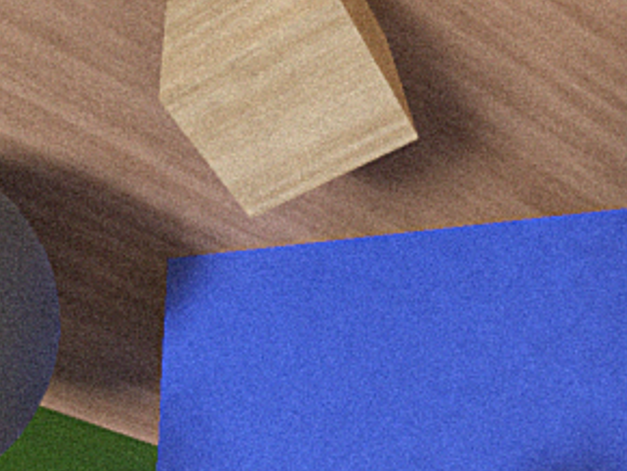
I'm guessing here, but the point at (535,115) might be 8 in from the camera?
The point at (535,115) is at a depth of 6.9 in.
